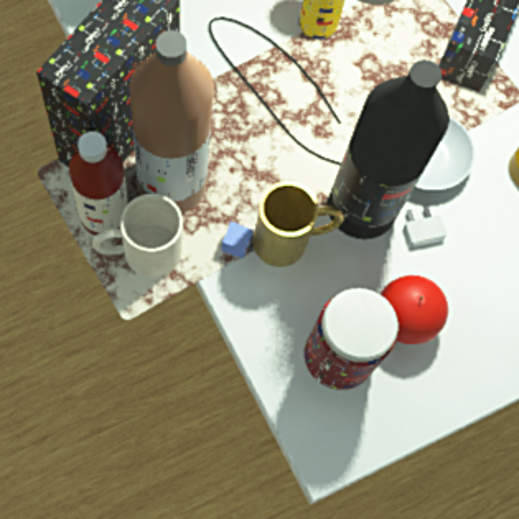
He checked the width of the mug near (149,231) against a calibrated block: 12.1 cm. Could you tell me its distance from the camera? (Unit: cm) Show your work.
True size ≈ 12.1 cm, as given
Edge pixels: (123, 214), (175, 266)
Size in the image = √((175 − 123)² + (266 − 214)²) = 74 px
Focal length ≈ 930 px
Distance = focal length × true size ÷ size in the image = 930 × 12.1 ÷ 74 = 152.1 cm
